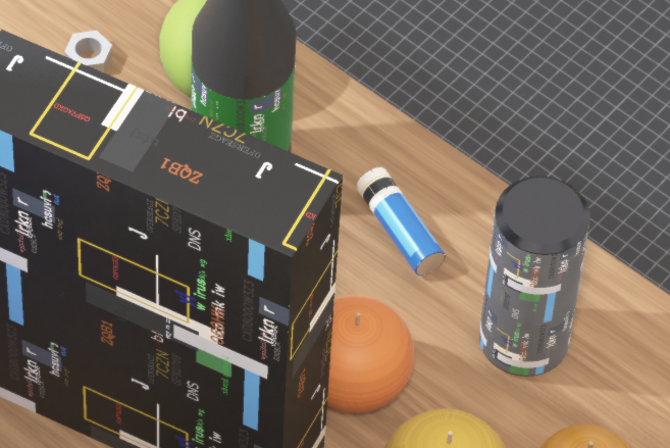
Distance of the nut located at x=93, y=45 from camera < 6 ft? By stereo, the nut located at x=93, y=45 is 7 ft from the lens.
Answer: no
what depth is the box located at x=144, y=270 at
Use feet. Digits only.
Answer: 6
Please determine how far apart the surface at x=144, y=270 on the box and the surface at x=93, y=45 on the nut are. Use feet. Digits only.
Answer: 1
